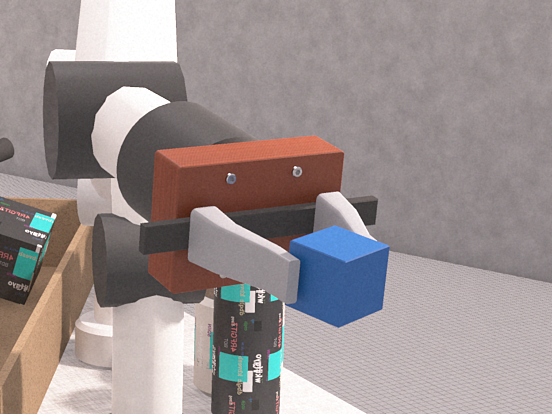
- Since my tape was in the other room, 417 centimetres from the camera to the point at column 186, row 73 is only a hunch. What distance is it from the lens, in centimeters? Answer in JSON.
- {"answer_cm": 510.4}
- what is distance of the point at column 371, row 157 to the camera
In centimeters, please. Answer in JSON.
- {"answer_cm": 470.9}
